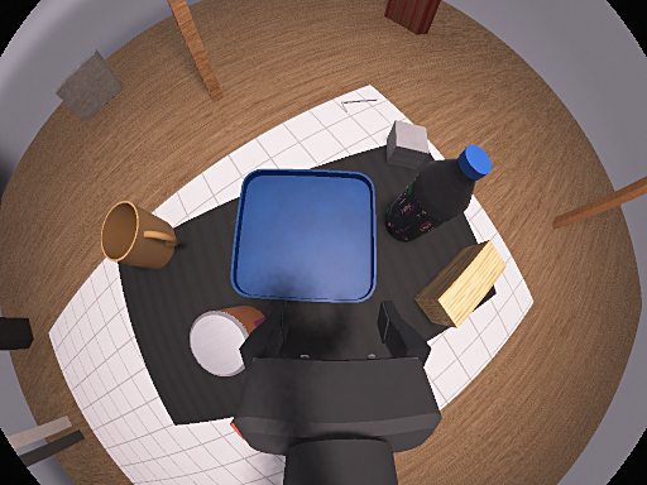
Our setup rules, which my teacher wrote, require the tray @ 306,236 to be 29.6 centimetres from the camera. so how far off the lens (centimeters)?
34.5
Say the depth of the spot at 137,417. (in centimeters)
26.2
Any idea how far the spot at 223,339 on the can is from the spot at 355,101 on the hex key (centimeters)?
46.3
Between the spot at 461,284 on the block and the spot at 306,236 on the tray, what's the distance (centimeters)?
23.1
